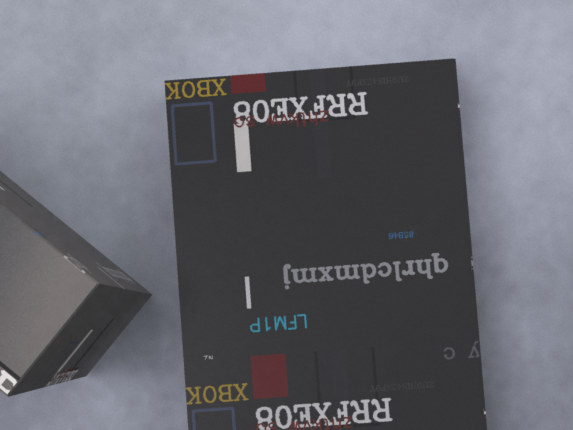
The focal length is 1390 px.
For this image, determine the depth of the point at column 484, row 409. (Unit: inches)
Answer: 28.9 inches
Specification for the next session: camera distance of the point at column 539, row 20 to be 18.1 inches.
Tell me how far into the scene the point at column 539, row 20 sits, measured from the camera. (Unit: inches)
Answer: 30.9 inches
